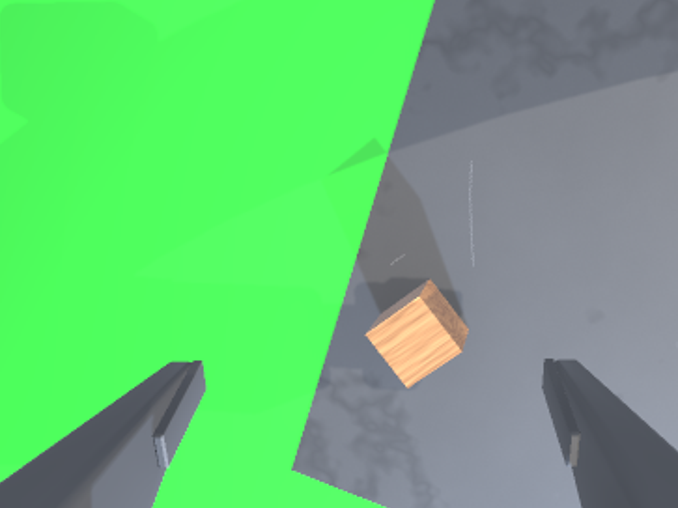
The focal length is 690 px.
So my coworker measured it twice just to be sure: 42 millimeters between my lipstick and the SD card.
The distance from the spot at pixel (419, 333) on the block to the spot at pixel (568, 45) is 100 millimeters.
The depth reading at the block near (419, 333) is 217 millimeters.
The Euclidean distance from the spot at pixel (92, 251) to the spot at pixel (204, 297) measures 47 millimeters.
